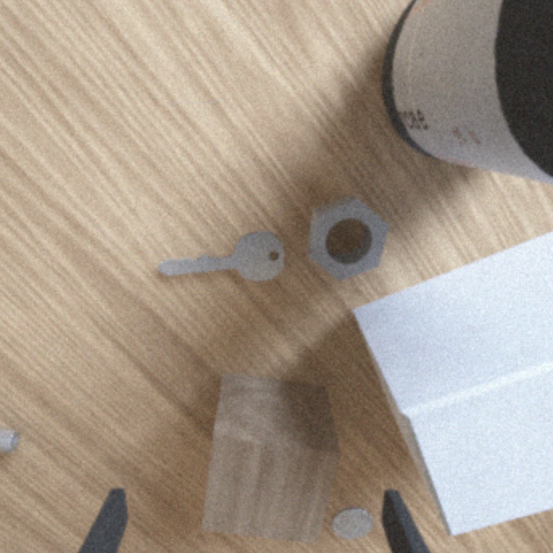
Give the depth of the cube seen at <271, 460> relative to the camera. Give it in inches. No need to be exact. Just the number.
6

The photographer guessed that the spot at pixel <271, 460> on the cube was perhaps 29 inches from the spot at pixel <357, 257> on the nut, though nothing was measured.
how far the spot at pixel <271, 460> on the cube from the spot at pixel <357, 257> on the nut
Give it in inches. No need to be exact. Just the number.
3

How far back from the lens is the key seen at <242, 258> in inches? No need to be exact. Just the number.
7

